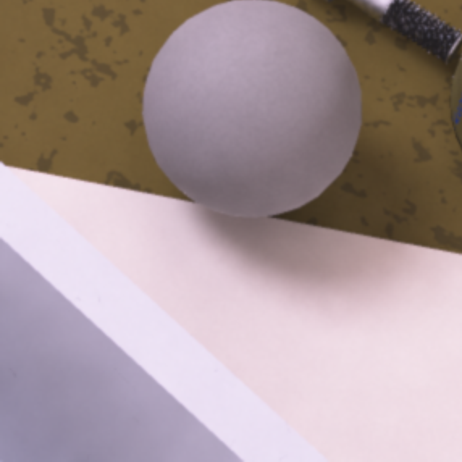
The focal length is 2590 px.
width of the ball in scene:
0.042 m
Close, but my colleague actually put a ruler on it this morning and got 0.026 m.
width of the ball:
0.026 m
